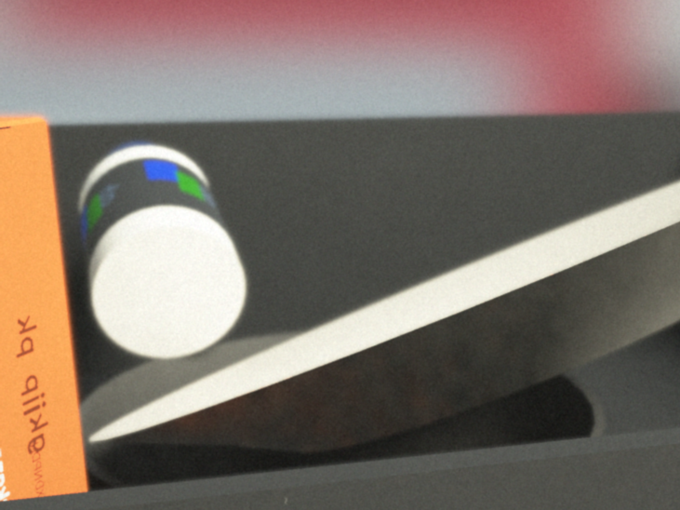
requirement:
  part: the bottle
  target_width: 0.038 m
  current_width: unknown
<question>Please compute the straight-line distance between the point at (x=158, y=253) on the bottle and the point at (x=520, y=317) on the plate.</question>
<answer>0.186 m</answer>
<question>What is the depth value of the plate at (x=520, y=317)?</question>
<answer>0.212 m</answer>
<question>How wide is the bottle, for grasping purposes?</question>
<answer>0.048 m</answer>
